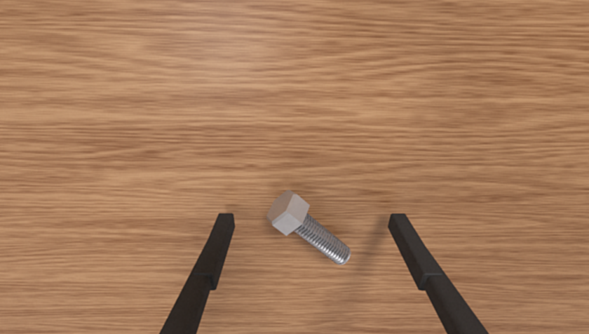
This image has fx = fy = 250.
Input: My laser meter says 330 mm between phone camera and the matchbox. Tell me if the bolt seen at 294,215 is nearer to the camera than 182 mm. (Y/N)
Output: Y.
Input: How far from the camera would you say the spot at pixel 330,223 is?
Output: The depth at the spot at pixel 330,223 is 144 mm.
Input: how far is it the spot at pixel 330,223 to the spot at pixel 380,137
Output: Between the spot at pixel 330,223 and the spot at pixel 380,137, the distance is 56 mm.
